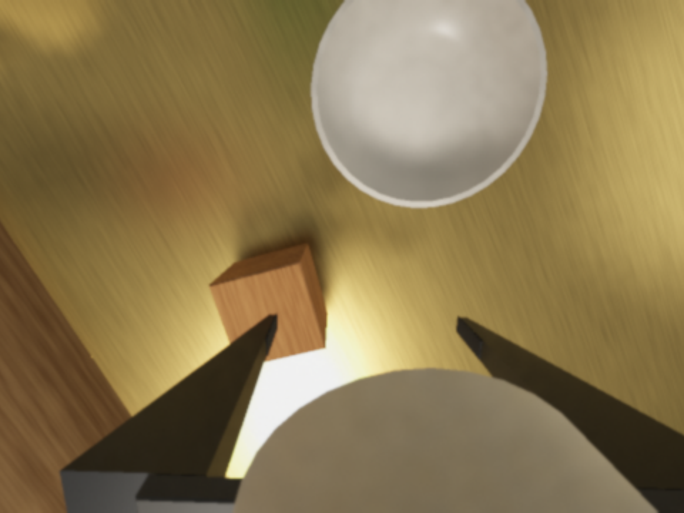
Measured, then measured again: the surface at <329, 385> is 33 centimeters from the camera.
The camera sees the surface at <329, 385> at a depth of 33 centimeters.
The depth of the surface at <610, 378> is 33.2 centimeters.
